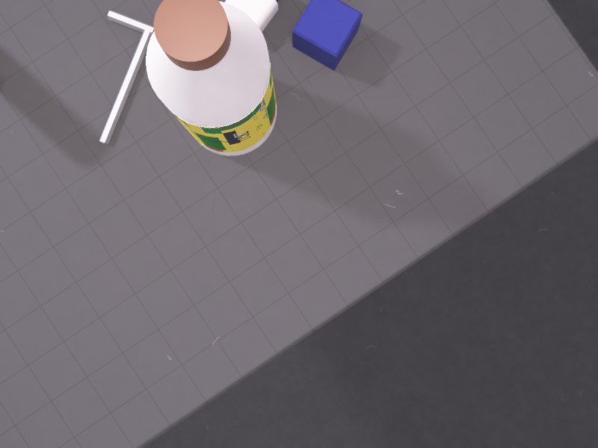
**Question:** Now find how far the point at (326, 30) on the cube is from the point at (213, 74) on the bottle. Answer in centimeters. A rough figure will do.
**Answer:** 13

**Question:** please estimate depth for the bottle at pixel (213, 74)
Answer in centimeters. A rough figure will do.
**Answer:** 28

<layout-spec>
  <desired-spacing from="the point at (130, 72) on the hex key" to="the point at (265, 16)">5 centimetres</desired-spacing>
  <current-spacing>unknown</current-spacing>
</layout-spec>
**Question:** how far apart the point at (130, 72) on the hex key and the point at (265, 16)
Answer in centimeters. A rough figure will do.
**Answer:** 9

